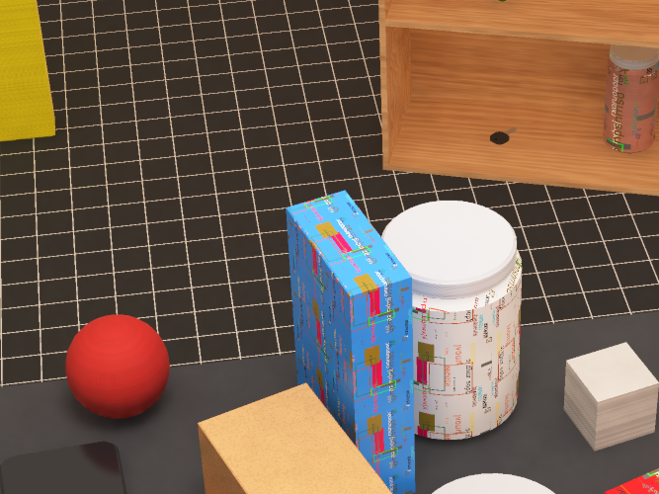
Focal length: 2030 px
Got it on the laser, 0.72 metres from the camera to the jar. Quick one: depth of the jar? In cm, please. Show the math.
Distance from the camera ~ 72.0 cm (from the question)
Answer: 72.0 cm
